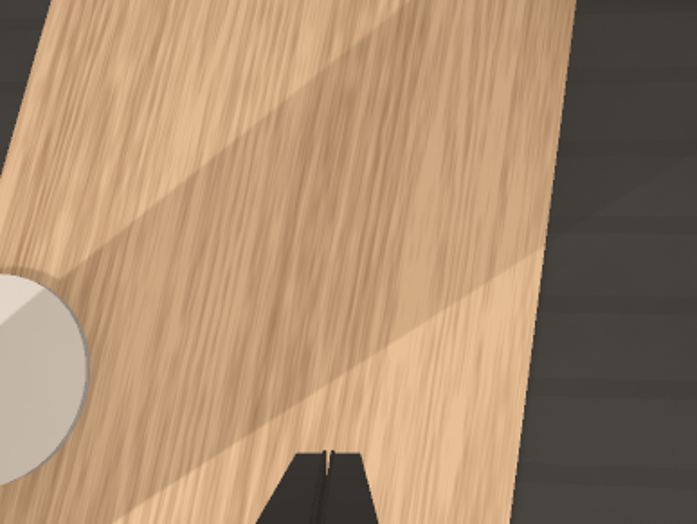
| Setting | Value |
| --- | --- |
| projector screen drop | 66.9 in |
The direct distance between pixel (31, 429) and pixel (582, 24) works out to 11.9 in.
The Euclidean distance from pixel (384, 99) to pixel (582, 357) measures 5.6 in.
